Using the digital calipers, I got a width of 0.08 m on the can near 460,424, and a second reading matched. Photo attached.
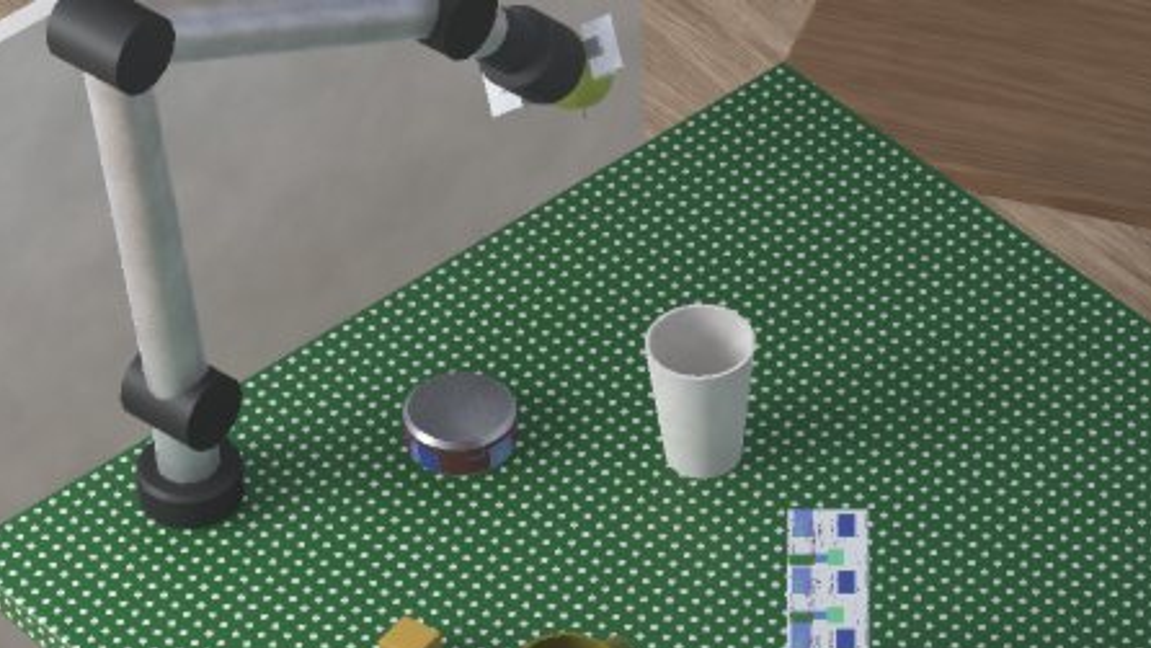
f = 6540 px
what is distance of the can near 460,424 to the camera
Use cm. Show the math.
True span: about 8.0 cm (given)
Opposite edges: (403, 423), (517, 423)
Span in the image = 517 - 403 = 114 px
Depth = focal length * true span / span in the image = 6540 * 8.0 / 114 = 458.9 cm
